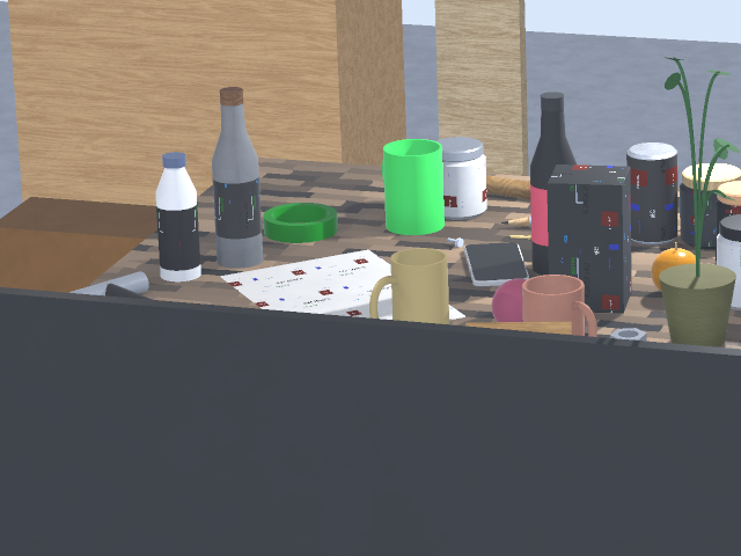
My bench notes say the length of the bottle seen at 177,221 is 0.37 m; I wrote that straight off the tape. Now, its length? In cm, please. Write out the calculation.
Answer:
Real span = 37.0 cm (as stated)
No estimate is needed, so the answer is 37.0 cm.
